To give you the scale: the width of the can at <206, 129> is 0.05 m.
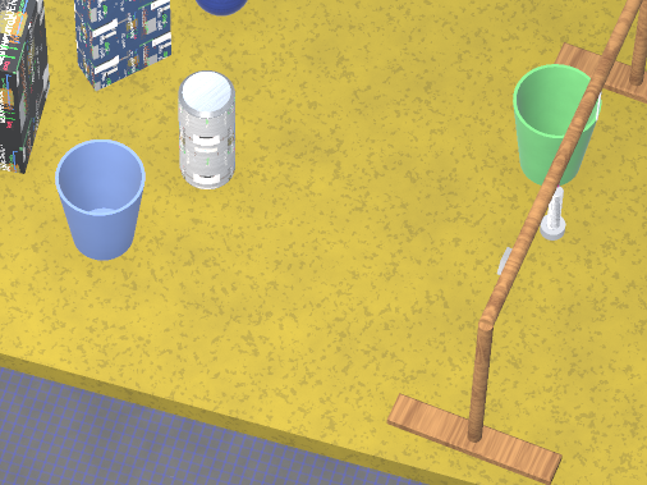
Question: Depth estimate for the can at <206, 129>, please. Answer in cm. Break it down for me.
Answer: Real size = 5.0 cm (your figure)
Edges: (179, 129), (234, 129)
Size in the image = 234 - 179 = 55 px
Focal length: about 3980 px
Depth = focal length * real size / size in the image = 3980 * 5.0 / 55 = 361.8 cm
